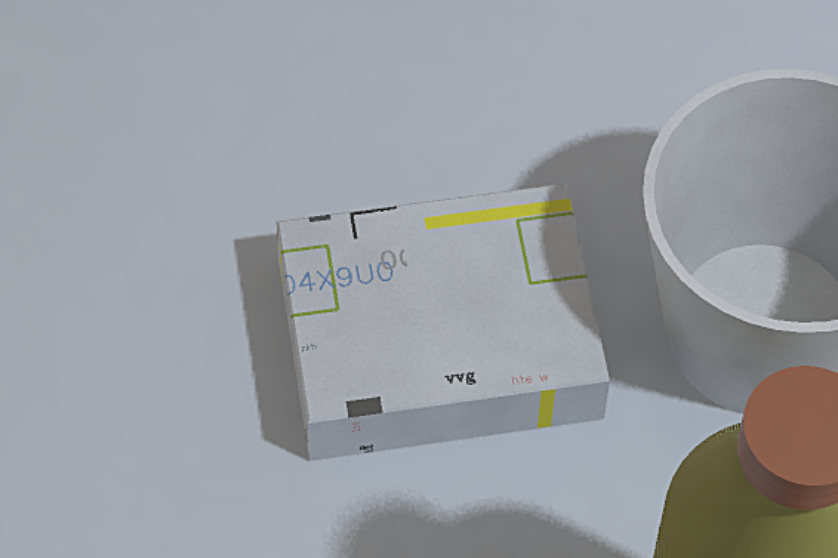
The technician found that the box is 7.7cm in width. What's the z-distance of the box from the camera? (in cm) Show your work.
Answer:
Physical span = 7.7 cm, as given
Opposite edges: (292, 341), (592, 298)
Span in the image = sqrt((592 - 292)^2 + (341 - 298)^2) = 303 px
Focal length ≈ 2840 px
Depth = focal length * physical span / span in the image = 2840 * 7.7 / 303 = 72.2 cm
